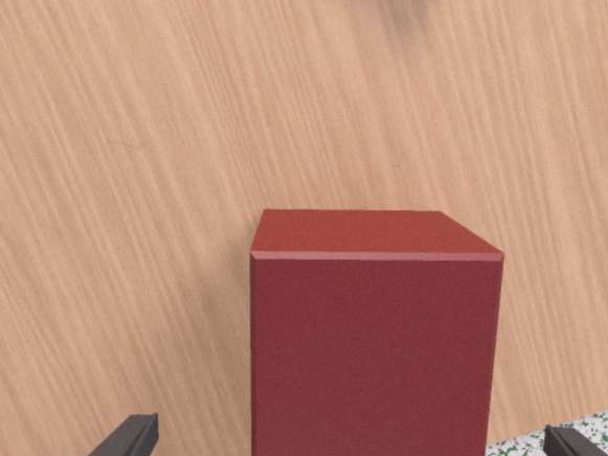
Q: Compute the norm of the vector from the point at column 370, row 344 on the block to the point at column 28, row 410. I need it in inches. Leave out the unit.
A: 5
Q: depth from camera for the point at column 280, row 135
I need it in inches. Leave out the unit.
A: 6.3
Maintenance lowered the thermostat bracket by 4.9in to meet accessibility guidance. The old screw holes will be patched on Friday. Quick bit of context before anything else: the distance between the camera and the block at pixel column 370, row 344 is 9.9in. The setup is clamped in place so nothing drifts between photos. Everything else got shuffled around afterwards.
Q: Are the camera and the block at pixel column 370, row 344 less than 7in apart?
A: no
